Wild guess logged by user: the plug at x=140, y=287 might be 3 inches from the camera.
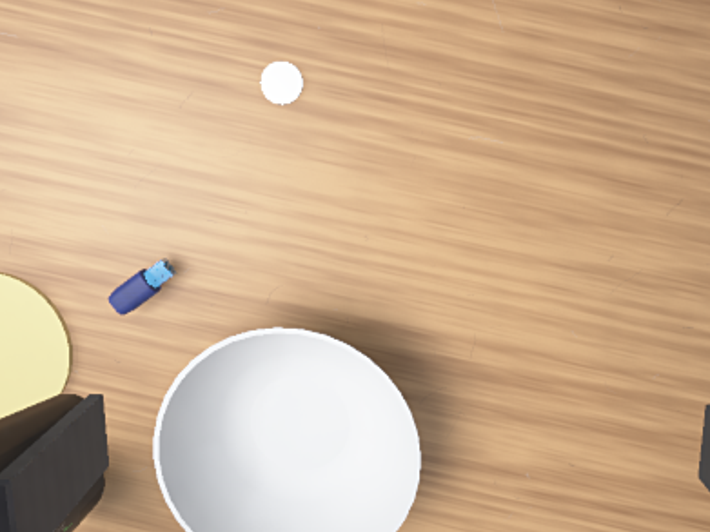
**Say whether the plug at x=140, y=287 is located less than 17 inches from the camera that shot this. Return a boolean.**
True

